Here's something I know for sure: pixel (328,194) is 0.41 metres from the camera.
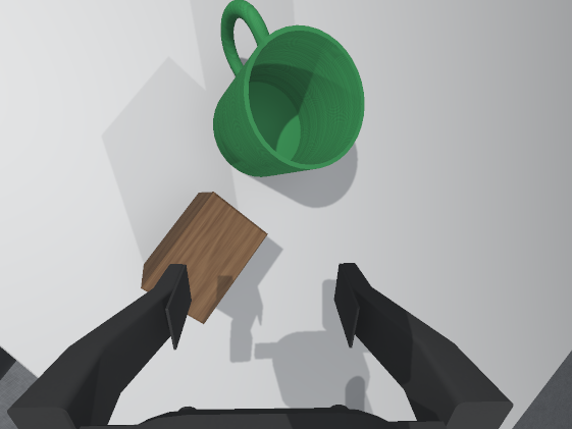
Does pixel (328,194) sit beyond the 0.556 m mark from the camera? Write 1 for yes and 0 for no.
0
